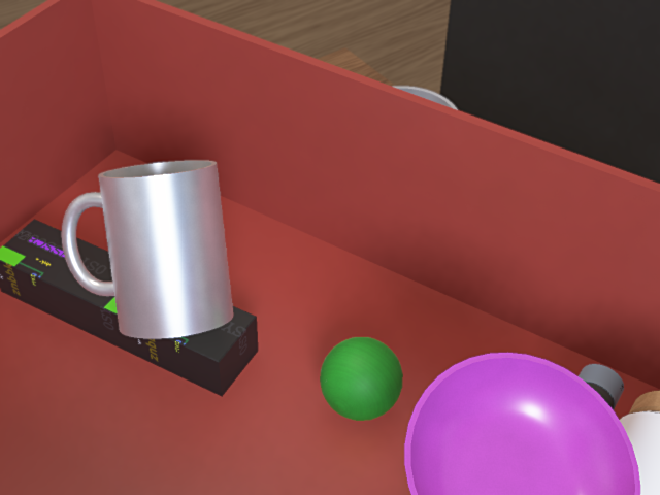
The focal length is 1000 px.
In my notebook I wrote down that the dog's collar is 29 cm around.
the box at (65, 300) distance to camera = 73 cm.
